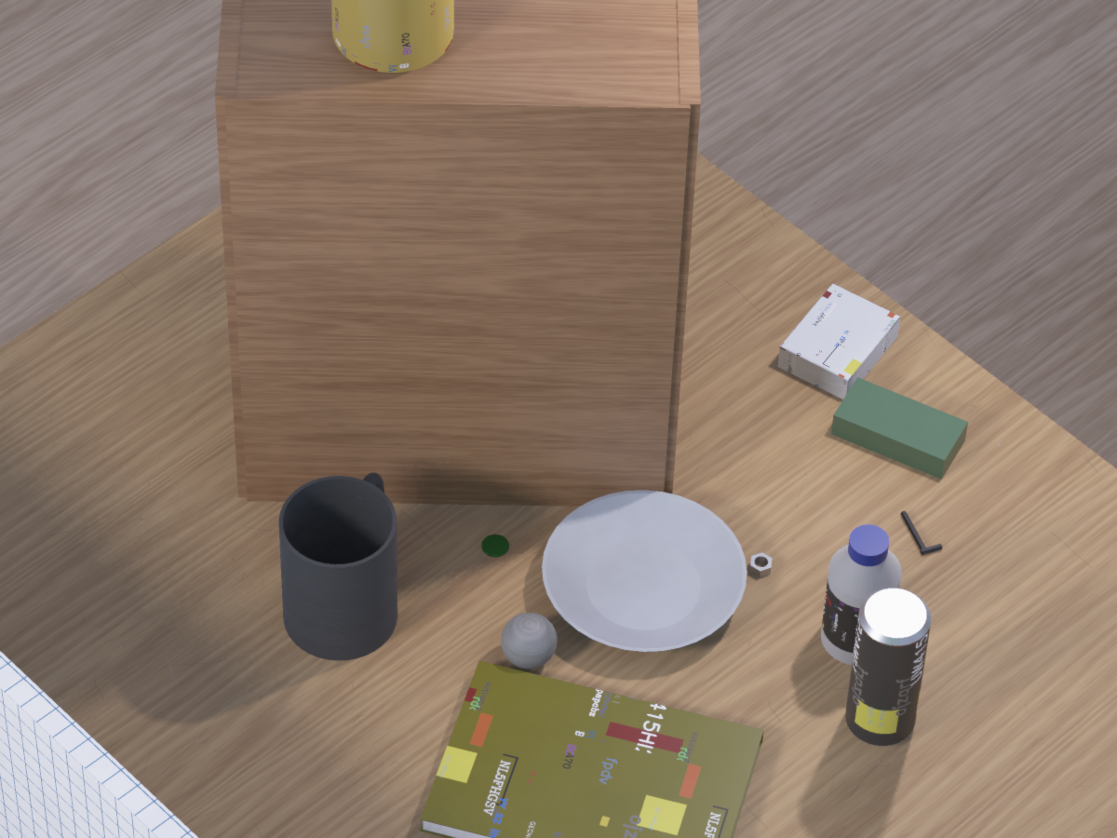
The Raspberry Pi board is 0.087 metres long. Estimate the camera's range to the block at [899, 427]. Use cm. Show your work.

True size ≈ 10.2 cm
Endpoints: (840, 404), (958, 451)
Size in the image = √((958 − 840)² + (451 − 404)²) = 127 px
Focal length ≈ 4000 px
Depth = focal length × true size ÷ size in the image = 4000 × 10.2 ÷ 127 = 321.3 cm
